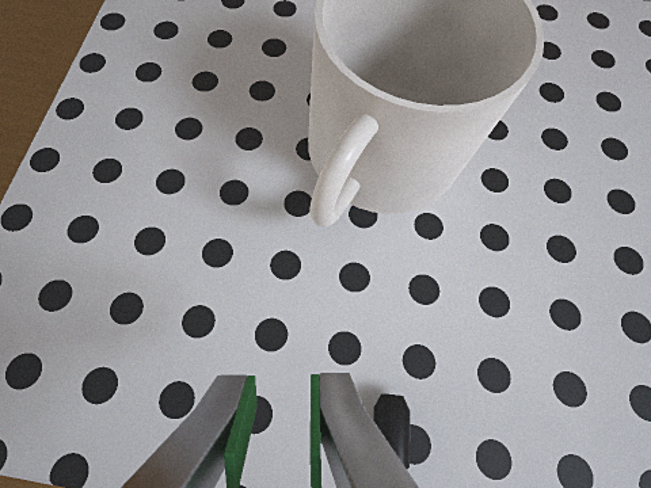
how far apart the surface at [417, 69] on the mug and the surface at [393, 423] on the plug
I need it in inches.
Approximately 7.5 inches.
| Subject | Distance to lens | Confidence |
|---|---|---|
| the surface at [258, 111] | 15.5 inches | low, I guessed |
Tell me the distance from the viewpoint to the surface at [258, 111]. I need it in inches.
It's about 9.4 inches away.
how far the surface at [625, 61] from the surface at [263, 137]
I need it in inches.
9.8 inches
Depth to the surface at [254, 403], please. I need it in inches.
The camera is 4.2 inches from the surface at [254, 403].
